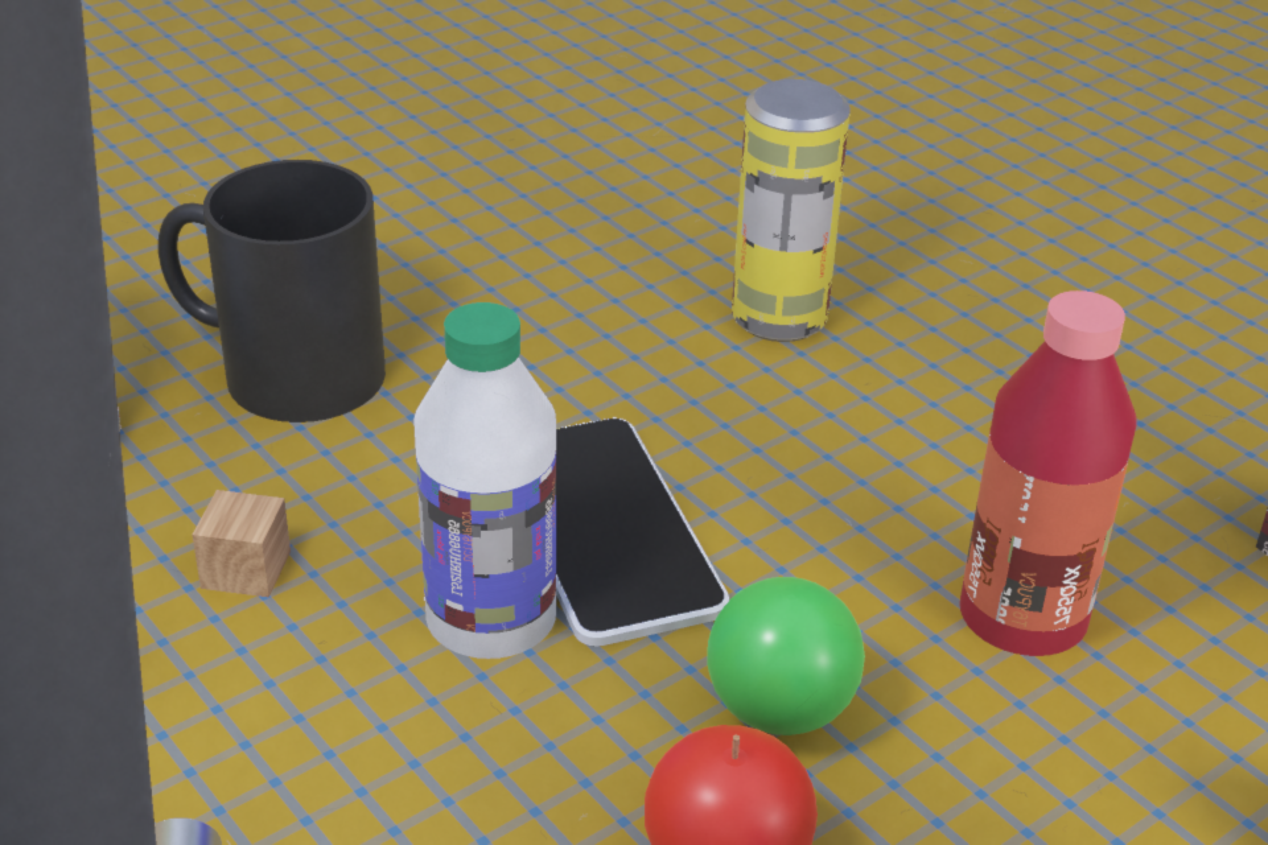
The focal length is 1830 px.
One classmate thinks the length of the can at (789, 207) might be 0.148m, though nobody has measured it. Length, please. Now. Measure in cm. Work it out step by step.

Depth: about 95.8 cm
Endpoints: (779, 341), (799, 79)
Apparent span = sqrt((799 - 779)^2 + (341 - 79)^2) = 263 px
Real span = depth * apparent span / focal length = 95.8 * 263 / 1830 = 13.8 cm
